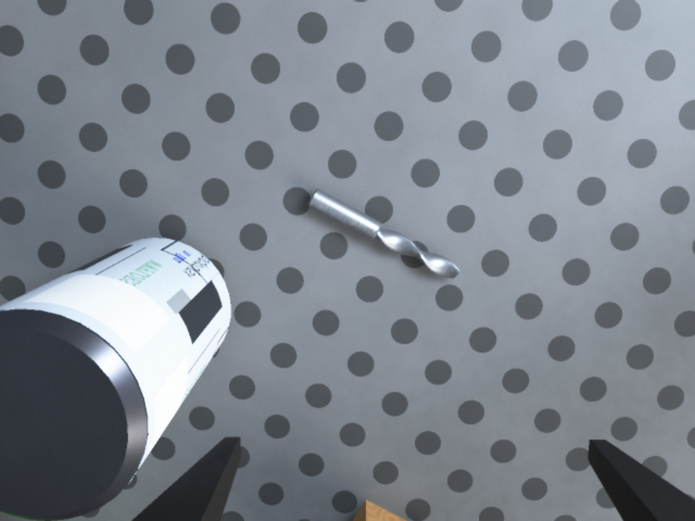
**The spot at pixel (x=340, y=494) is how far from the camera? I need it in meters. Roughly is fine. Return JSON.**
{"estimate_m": 0.31}

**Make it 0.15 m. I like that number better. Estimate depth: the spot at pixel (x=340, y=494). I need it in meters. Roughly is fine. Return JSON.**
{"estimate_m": 0.31}

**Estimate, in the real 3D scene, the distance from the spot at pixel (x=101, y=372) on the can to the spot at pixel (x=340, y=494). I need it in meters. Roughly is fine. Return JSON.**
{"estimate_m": 0.18}

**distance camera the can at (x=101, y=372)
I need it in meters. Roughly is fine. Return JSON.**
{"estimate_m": 0.17}

